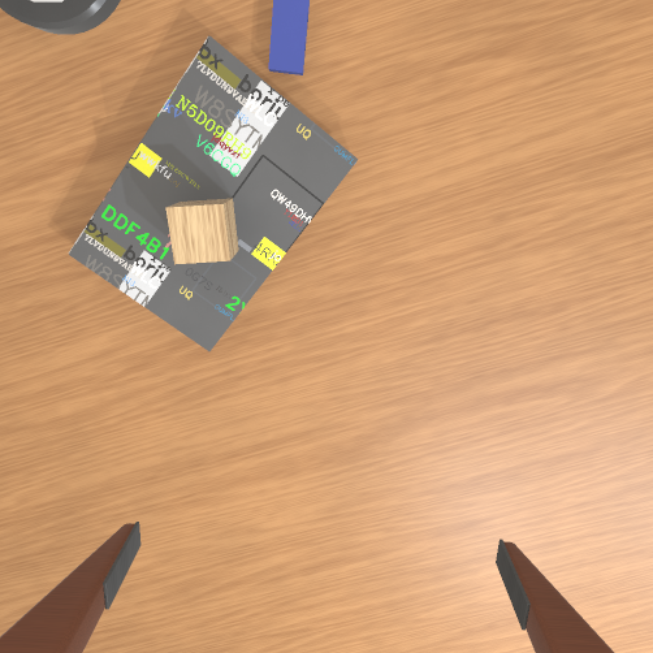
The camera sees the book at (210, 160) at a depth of 33.9 centimetres.
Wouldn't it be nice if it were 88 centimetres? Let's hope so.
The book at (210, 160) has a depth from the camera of 33.9 centimetres.
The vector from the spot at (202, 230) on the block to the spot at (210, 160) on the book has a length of 5.3 centimetres.
